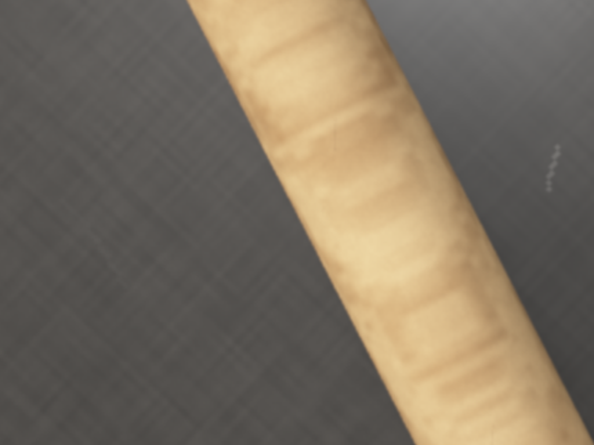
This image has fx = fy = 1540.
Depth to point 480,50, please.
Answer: Around 0.253m.
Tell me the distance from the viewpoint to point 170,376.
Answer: Around 0.258m.
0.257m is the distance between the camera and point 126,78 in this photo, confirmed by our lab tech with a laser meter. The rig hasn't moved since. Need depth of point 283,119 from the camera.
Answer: Around 0.232m.
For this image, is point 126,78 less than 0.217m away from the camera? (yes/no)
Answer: No.
